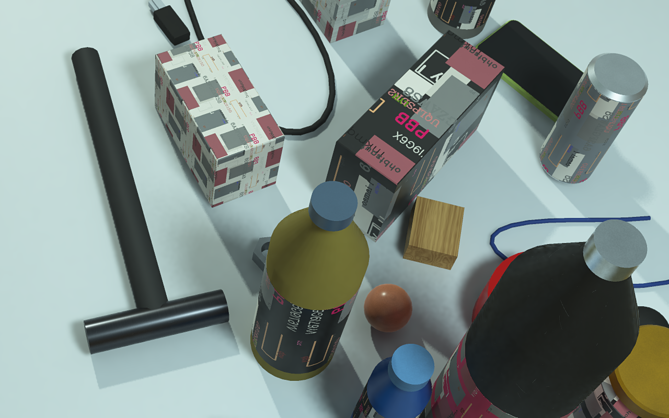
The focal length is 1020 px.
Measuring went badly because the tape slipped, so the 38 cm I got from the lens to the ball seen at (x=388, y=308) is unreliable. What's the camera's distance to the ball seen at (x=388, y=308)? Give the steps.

Actual size ≈ 3.9 cm
Opposite edges: (364, 308), (412, 308)
Apparent size = 412 - 364 = 48 px
Distance = focal length · actual size / apparent size = 1020 · 3.9 / 48 = 82.9 cm
